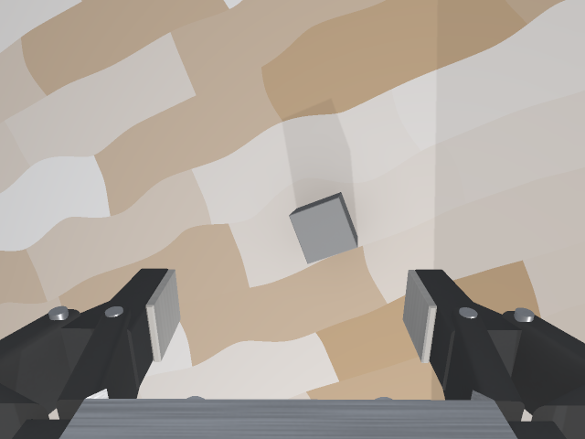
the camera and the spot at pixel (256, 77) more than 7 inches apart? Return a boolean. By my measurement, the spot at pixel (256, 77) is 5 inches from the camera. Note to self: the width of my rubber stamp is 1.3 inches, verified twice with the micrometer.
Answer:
False
